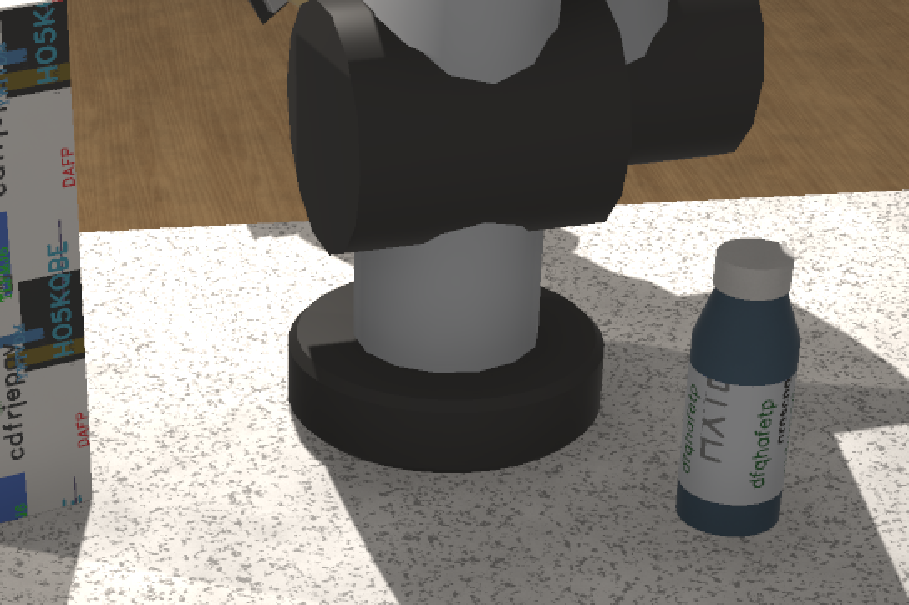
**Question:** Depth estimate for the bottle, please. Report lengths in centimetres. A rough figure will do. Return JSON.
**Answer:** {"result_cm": 90}

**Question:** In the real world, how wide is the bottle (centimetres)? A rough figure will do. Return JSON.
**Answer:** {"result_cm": 4}

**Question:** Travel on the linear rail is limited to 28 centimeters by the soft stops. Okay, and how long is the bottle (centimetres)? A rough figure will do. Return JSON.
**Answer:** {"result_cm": 12}

